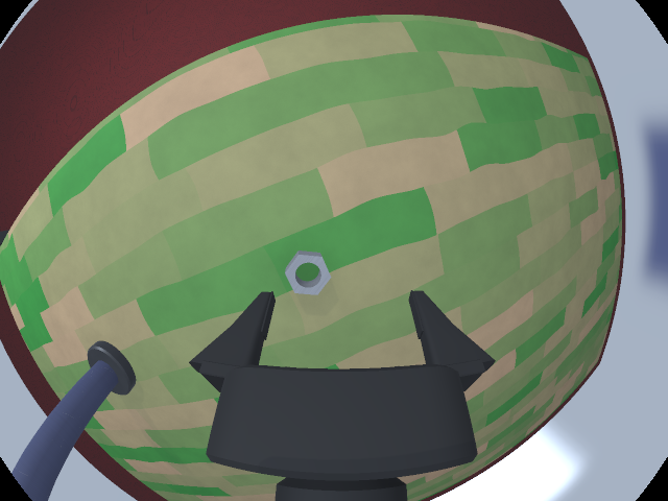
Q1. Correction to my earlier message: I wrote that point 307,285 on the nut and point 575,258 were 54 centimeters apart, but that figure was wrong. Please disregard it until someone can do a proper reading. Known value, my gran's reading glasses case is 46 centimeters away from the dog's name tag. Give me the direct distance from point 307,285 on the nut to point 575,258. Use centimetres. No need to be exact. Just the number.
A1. 53

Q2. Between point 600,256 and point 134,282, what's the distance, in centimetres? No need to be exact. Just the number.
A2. 94

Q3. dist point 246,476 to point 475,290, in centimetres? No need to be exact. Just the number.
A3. 53

